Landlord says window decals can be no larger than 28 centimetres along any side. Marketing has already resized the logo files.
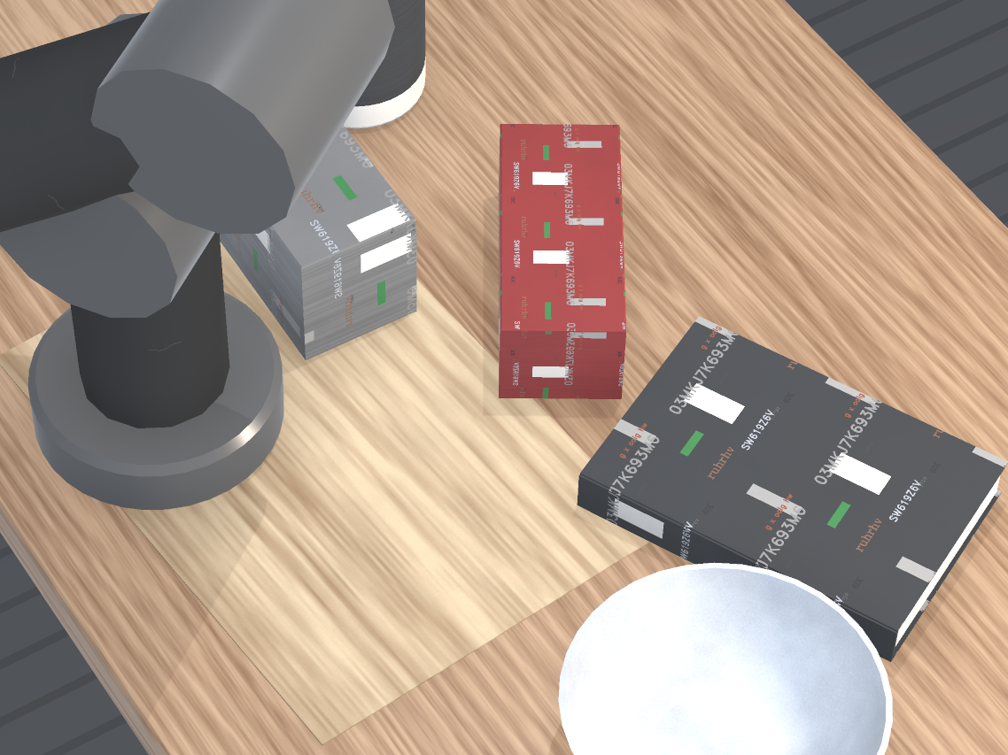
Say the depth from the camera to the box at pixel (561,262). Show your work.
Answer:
Actual span ≈ 6.2 cm
Edges: (499, 261), (624, 261)
Apparent span = 624 - 499 = 125 px
Focal length ≈ 3240 px
Depth = focal length * actual span / apparent span = 3240 * 6.2 / 125 = 160.7 cm
